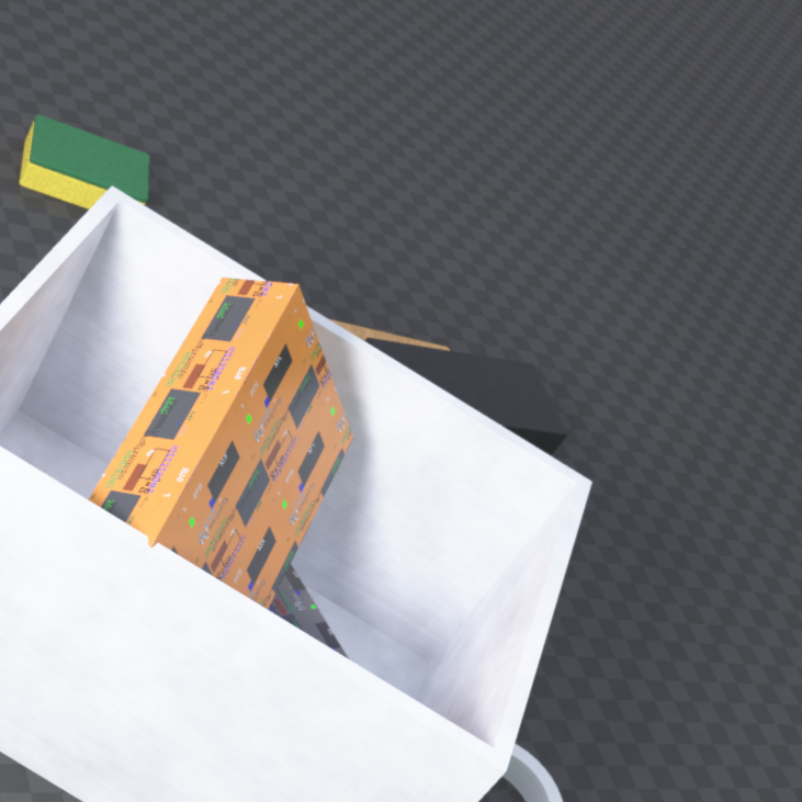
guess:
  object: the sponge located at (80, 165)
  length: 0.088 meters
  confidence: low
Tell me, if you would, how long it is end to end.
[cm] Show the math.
Depth ~ 152.3 cm
Opposite edges: (25, 148), (147, 191)
Size in pixels = sqrt((147 - 25)**2 + (191 - 148)**2) = 129 px
Focal length ~ 1680 px
True size = depth * size in pixels / focal length = 152.3 * 129 / 1680 = 11.7 cm
